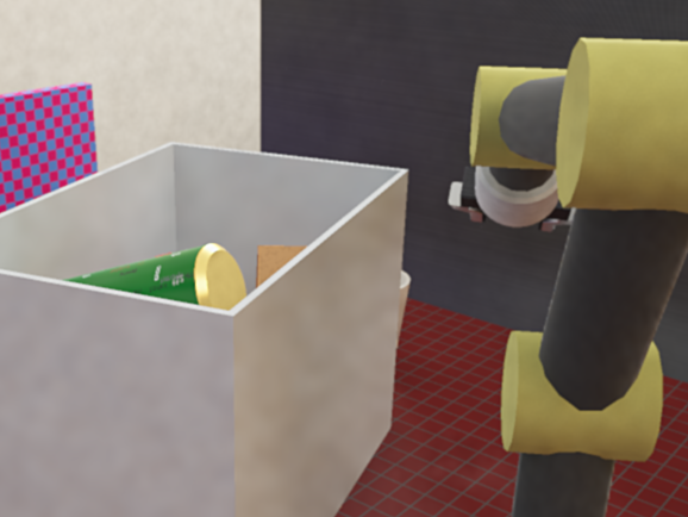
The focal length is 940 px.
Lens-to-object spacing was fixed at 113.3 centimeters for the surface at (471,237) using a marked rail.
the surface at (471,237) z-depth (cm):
113.3
